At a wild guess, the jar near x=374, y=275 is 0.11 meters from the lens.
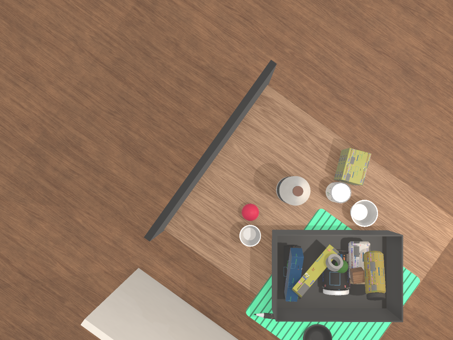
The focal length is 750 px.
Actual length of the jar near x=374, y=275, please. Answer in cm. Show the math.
Depth ≈ 224.2 cm
Edges: (373, 250), (376, 299)
Span in the image = √((376 − 373)² + (299 − 250)²) = 49 px
True span = depth × span in the image / focal length = 224.2 × 49 / 750 = 14.6 cm
